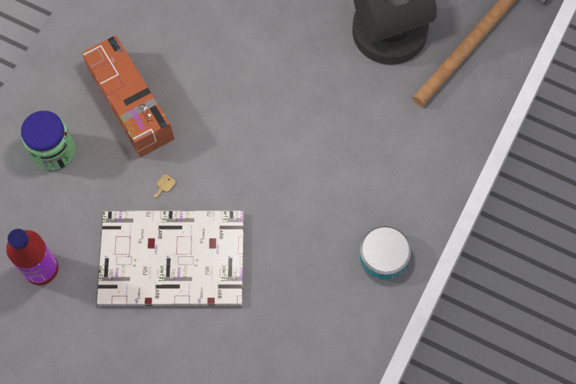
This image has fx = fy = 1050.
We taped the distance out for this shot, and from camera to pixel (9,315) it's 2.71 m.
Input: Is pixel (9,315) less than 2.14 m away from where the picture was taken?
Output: No
